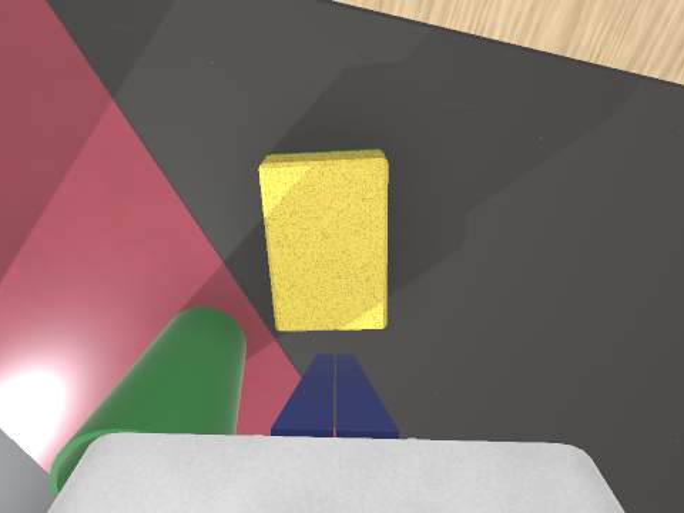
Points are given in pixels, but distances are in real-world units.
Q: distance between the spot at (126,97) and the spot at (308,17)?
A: 4 in
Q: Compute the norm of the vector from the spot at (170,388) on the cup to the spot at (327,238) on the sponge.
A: 4.1 in
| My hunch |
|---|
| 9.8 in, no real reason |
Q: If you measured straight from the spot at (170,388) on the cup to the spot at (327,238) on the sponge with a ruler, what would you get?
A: 4.1 in
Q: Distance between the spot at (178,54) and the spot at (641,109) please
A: 9.2 in
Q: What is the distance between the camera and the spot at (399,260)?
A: 10.8 in
